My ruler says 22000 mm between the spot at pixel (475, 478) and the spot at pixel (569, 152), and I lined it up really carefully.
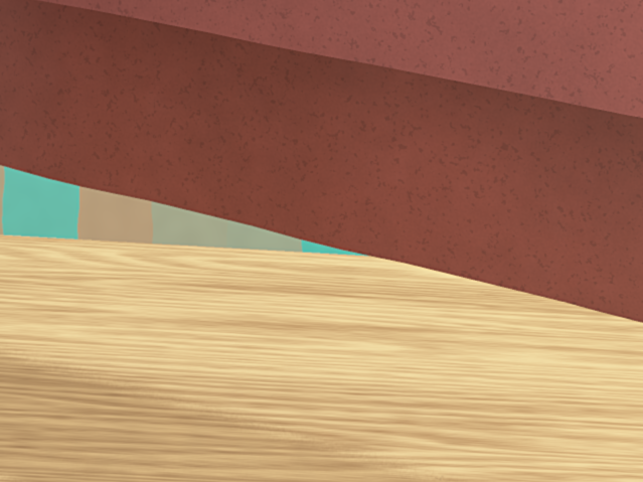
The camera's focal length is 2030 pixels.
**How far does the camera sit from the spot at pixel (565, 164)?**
533 mm

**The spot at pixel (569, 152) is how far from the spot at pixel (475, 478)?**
Roughly 230 mm. The 22000 mm figure must have the wrong number or unit.

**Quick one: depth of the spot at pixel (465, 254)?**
557 mm

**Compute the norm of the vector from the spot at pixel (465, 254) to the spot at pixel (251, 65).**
81 mm

